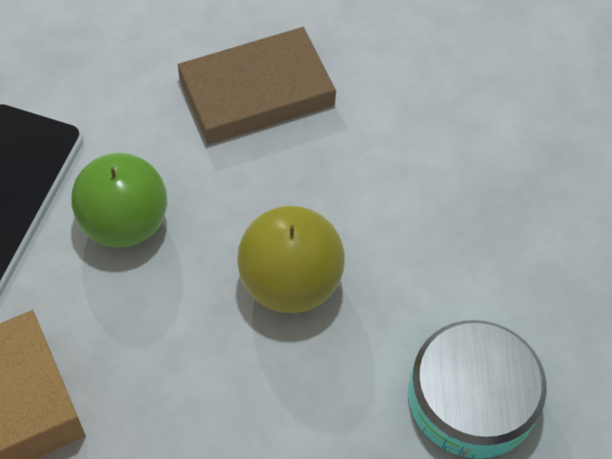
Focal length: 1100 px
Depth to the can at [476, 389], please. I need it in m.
0.696 m
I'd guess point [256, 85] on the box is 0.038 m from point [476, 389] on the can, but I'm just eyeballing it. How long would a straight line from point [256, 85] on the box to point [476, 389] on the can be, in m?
0.287 m
